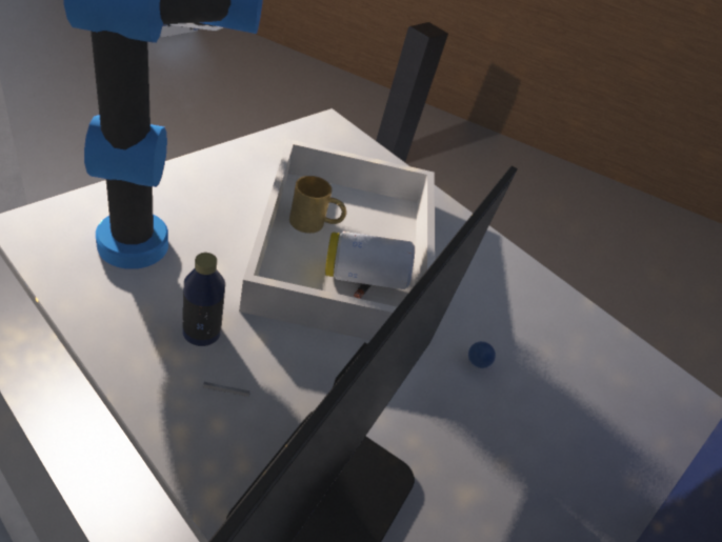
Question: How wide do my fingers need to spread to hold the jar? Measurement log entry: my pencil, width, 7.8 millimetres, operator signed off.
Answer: Roughly 80 millimetres

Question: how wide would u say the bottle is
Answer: Roughly 55 millimetres

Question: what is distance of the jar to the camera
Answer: Roughly 968 millimetres

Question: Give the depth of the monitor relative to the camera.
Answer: Roughly 455 millimetres

